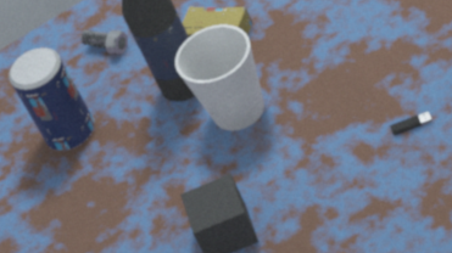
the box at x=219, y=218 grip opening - 0.06 m.
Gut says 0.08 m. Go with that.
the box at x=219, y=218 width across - 0.06 m.
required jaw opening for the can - 0.06 m.
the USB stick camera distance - 1.97 m.
